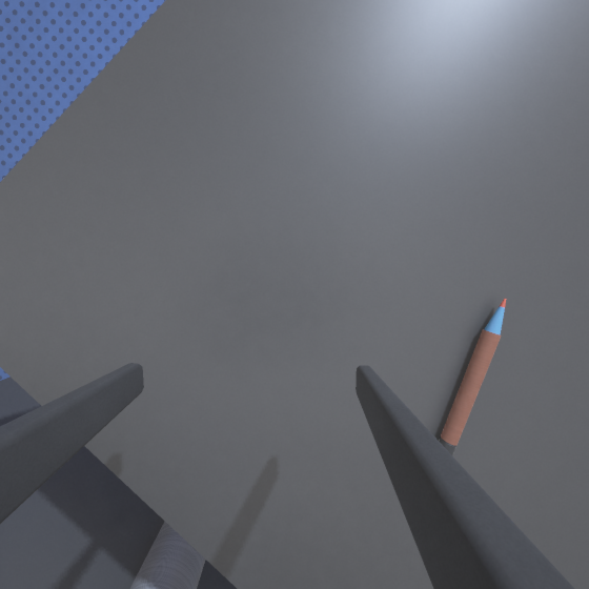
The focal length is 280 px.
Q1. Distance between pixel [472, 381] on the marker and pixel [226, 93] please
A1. Approx. 25 centimeters

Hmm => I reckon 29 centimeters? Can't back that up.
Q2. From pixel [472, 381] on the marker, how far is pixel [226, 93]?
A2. Approx. 25 centimeters

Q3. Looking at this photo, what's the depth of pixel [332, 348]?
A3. Approx. 20 centimeters

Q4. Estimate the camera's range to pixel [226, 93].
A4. Approx. 18 centimeters

